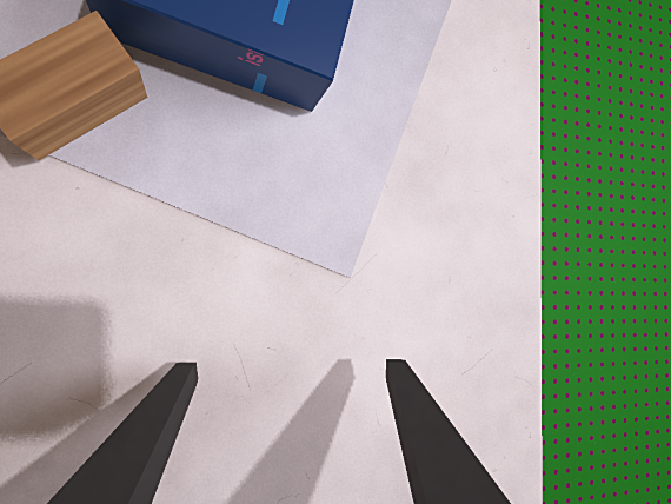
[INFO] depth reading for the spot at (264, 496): 18.2 cm
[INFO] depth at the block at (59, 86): 14.2 cm
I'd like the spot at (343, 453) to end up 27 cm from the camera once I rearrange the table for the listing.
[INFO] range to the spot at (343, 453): 19.2 cm
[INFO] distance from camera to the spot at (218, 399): 17.8 cm
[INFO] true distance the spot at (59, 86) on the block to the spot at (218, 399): 12.6 cm
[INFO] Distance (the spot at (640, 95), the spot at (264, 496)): 163.5 cm
